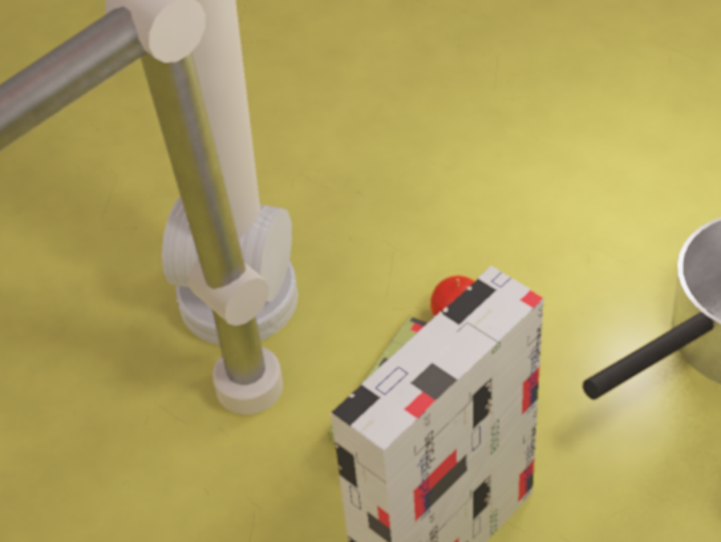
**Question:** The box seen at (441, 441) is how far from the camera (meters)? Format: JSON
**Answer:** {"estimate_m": 1.118}

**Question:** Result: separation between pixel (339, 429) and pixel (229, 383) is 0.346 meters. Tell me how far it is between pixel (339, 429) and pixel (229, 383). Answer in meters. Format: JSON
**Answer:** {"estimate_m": 0.346}

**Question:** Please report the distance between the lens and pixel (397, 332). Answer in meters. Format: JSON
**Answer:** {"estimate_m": 1.377}

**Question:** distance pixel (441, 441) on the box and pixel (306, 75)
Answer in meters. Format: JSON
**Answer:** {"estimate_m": 0.755}

